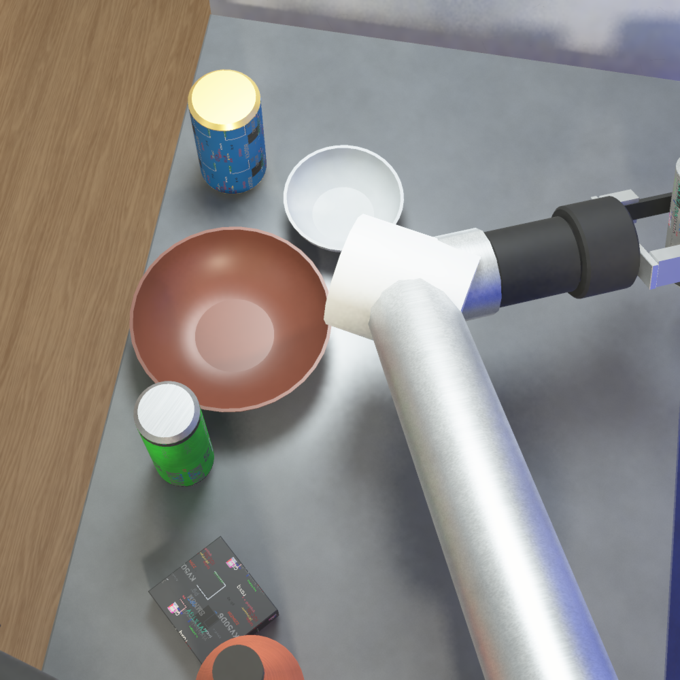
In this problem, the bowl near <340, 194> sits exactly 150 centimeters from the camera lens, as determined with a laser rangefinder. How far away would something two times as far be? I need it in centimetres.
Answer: 300 centimeters
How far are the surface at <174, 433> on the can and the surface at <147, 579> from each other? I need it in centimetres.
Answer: 21.3 centimeters
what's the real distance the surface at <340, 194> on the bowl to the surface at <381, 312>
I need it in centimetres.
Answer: 38 centimeters
